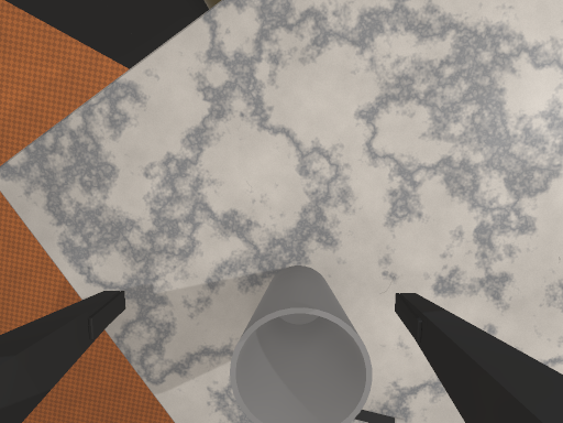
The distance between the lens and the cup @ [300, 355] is 10 inches.
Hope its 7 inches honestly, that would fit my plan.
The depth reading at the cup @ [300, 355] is 10 inches.
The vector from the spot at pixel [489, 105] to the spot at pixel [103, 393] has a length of 50 inches.
